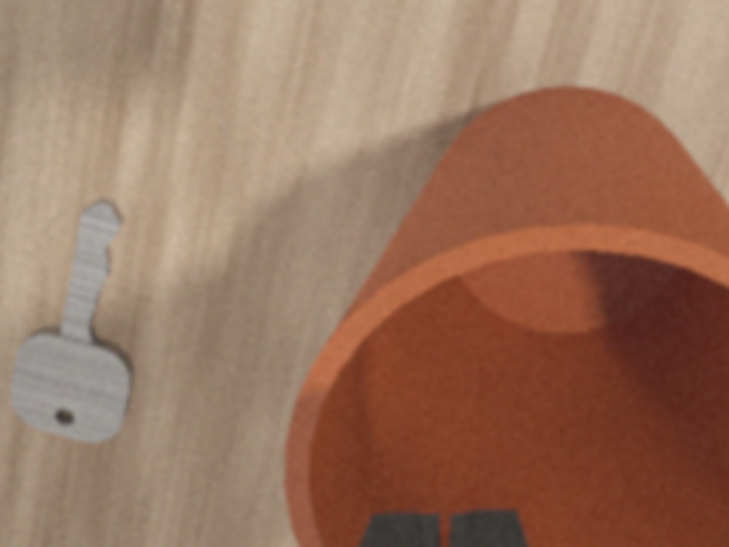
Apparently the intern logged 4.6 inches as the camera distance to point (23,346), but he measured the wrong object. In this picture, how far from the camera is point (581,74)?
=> 8.5 inches
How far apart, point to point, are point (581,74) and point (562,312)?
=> 1.8 inches
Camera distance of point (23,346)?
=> 9.9 inches
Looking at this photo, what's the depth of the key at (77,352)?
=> 9.9 inches
